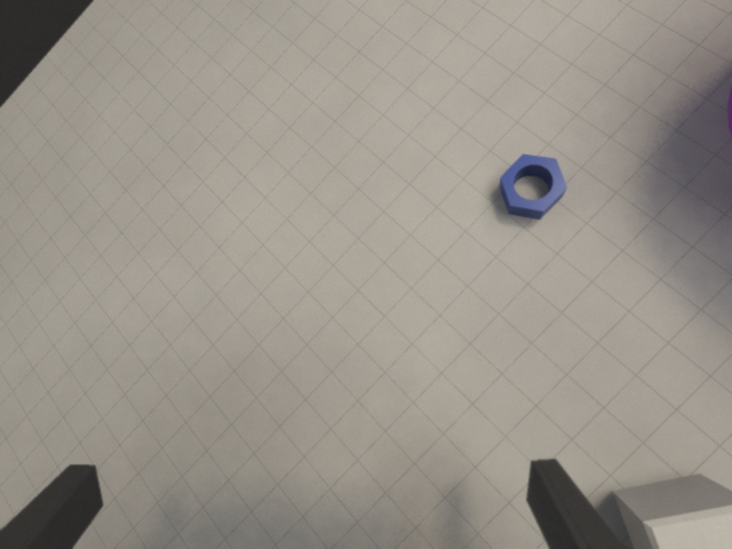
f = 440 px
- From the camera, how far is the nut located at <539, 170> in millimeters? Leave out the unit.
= 155
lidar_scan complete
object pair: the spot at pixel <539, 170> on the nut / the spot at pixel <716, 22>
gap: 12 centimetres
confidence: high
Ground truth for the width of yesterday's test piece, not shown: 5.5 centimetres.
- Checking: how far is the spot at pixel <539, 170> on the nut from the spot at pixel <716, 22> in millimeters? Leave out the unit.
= 120
